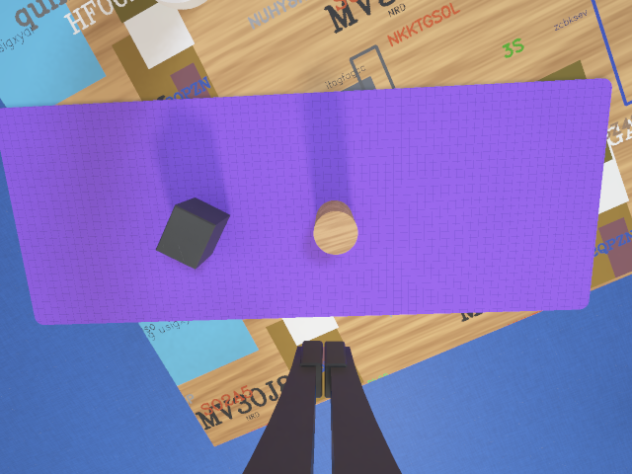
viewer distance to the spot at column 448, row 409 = 133.5cm
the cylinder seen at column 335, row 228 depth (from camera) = 36.7cm
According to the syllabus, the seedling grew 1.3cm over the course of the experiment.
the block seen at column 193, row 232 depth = 38.8cm
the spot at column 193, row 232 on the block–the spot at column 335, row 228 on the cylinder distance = 13.8cm
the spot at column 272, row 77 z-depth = 41.6cm
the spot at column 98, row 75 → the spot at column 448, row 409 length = 135.4cm
